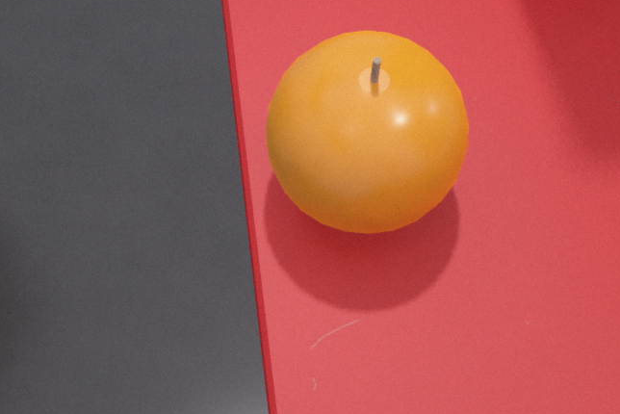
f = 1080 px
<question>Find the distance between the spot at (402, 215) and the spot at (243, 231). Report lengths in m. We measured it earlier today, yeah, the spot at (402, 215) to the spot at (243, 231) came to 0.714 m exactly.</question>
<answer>0.714 m.</answer>
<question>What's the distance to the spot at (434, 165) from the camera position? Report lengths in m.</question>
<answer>0.262 m.</answer>
